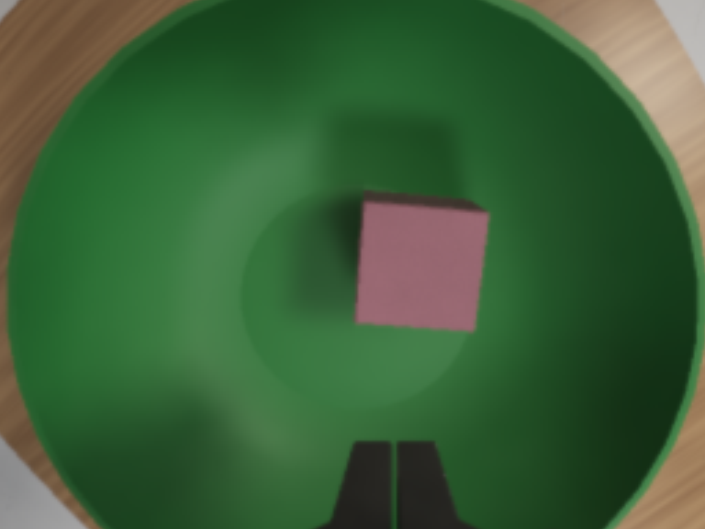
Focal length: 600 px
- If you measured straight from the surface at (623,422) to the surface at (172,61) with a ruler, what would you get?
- Roughly 155 mm.
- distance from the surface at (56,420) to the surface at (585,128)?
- Close to 161 mm.
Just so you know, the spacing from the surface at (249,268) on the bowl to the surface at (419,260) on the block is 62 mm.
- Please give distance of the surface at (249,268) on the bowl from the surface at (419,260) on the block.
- 62 mm
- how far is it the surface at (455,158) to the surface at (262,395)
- It comes to 99 mm.
